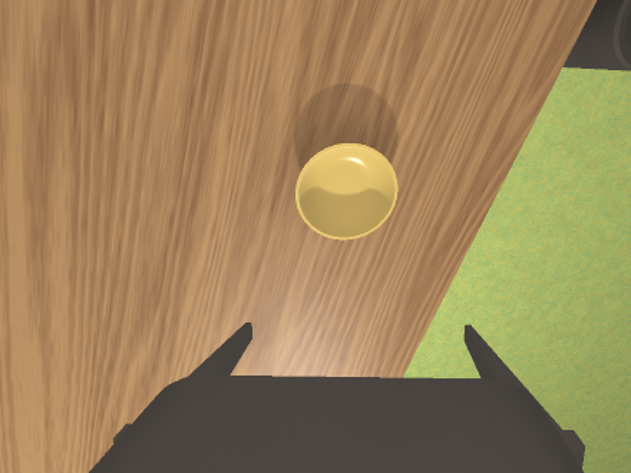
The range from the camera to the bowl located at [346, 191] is 0.35 m.
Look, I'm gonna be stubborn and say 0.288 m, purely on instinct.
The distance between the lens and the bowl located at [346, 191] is 0.35 m.
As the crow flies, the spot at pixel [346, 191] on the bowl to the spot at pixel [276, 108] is 0.104 m.
